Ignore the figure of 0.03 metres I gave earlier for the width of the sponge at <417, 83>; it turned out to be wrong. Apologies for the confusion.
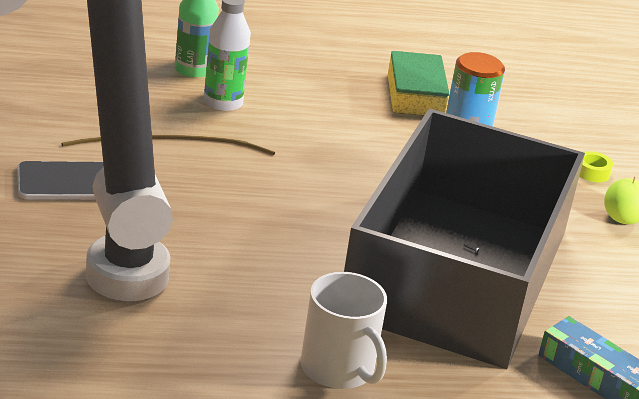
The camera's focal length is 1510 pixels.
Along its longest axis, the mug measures 0.12 metres.
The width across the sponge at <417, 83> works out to 0.08 metres.
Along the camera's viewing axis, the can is 1.98 metres out.
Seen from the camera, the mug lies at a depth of 1.56 metres.
